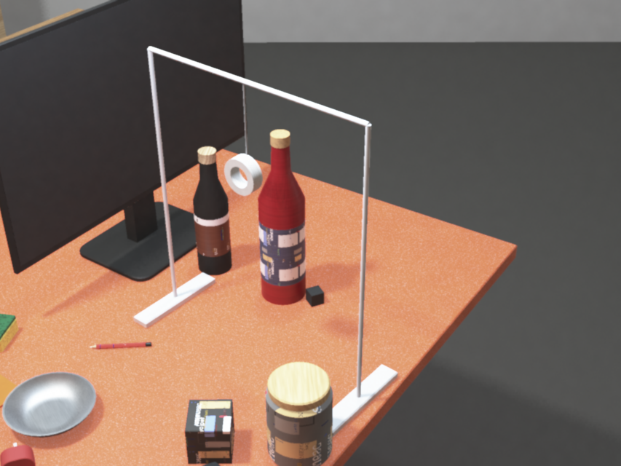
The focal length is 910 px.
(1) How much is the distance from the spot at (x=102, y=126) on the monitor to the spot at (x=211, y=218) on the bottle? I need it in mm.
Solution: Looks like 233 mm.
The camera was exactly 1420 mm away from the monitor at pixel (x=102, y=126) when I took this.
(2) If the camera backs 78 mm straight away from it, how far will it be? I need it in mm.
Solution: Going by the figure you gave, it's 1498 mm.
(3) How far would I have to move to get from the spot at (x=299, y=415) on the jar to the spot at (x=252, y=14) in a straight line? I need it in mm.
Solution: It comes to 3408 mm.
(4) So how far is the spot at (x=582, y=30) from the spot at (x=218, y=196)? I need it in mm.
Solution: It comes to 3322 mm.
